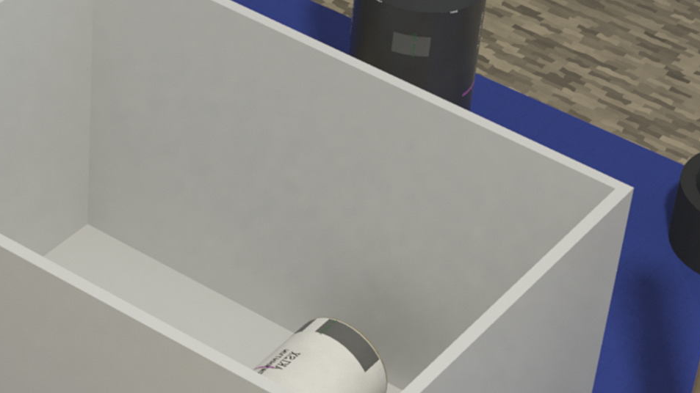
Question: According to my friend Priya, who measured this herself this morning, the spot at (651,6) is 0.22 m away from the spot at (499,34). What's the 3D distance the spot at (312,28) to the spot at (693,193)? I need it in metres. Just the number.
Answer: 0.35

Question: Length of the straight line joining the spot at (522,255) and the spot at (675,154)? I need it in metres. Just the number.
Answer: 1.43

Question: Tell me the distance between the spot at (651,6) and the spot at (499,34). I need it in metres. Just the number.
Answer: 0.22

